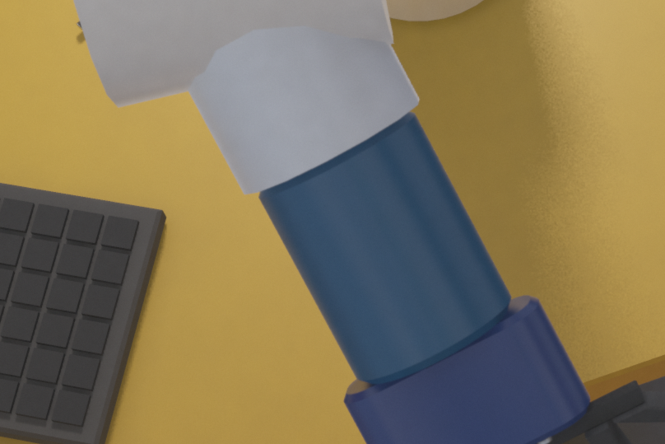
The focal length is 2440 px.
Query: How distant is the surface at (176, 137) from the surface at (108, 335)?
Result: 11.8 cm.
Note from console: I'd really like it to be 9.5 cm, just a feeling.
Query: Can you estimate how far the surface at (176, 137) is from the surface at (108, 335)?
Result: 11.8 cm.
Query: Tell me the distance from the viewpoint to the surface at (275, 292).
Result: 124.3 cm.
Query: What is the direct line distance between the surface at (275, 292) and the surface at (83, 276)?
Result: 9.8 cm.
